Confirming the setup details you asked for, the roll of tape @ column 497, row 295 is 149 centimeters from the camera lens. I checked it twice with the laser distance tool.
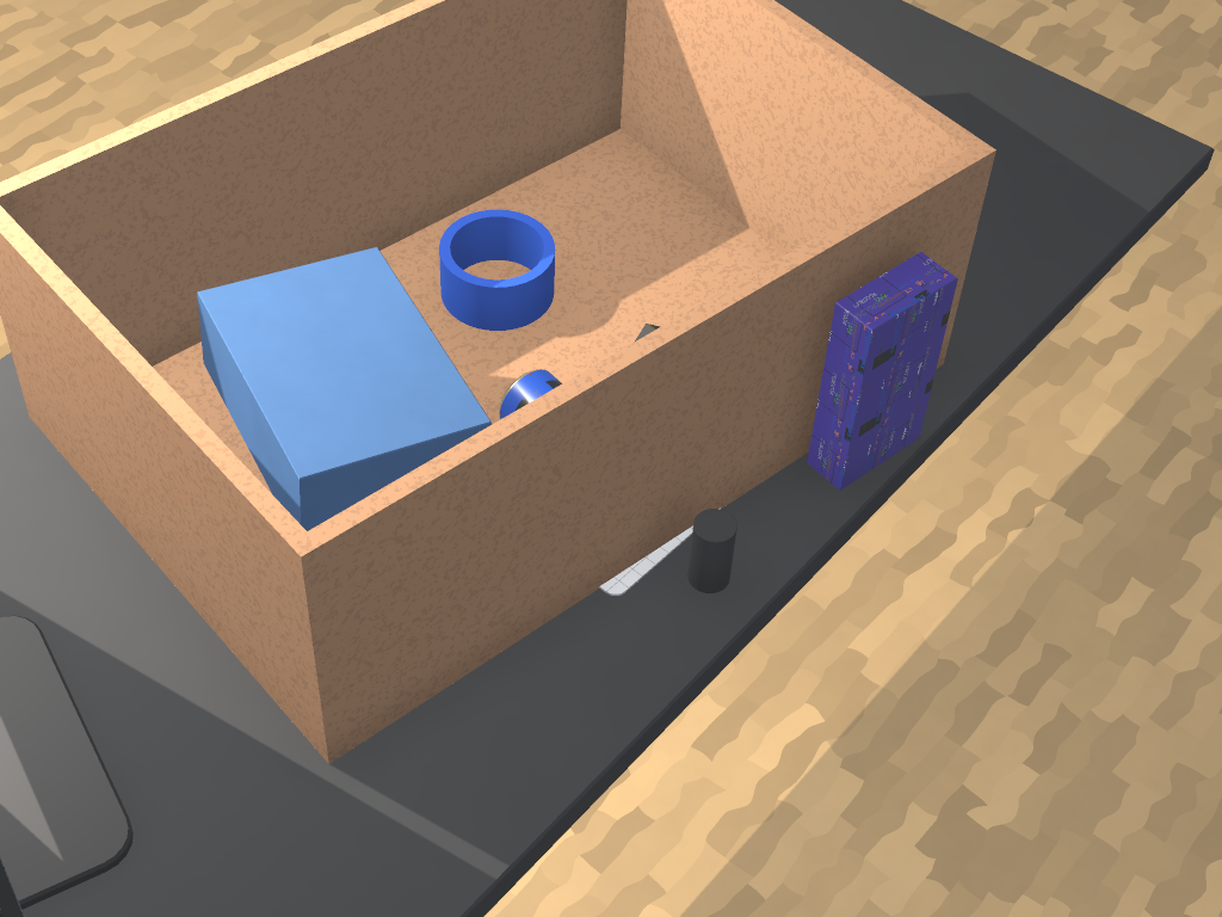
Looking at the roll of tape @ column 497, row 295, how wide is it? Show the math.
Distance from the camera = 149.0 cm (as stated)
Edges: (440, 269), (554, 269)
Apparent size = 554 - 440 = 114 px
Focal length ≈ 1860 px
True size = distance from the camera × apparent size / focal length = 149.0 × 114 / 1860 = 9.1 cm
